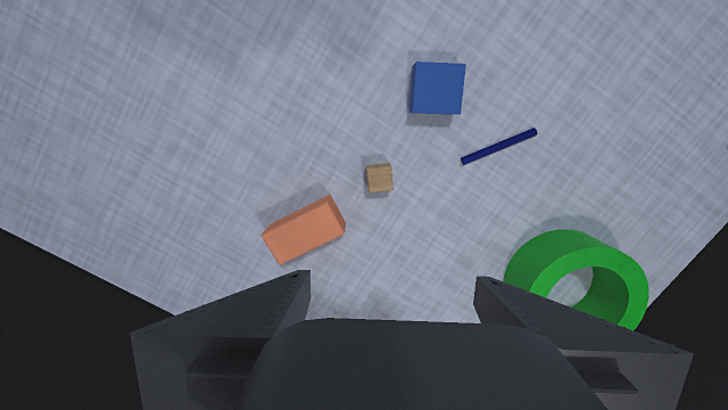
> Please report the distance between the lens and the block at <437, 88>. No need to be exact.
That's 28 cm.
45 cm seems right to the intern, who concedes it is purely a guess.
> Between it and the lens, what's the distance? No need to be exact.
About 28 cm.
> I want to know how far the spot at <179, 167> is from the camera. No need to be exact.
Maybe 31 cm.
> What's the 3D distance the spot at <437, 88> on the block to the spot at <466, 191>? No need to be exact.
~10 cm
